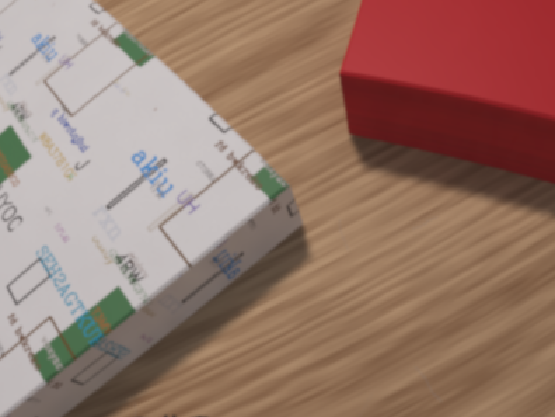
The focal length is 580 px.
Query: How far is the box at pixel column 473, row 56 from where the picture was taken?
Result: 0.153 meters
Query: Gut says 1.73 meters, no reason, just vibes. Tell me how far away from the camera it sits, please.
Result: 0.153 meters
